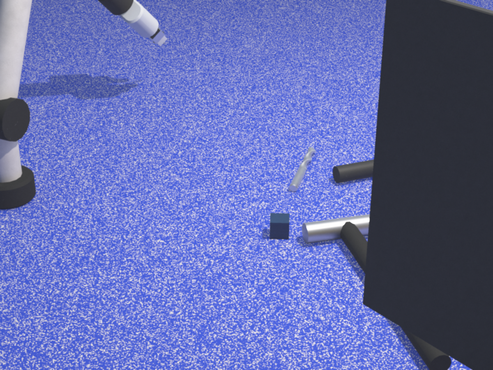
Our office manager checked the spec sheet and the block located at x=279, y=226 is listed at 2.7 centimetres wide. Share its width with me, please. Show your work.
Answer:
True size = 2.7 cm (from the question)
There's nothing to calculate: the width is 2.7 cm.
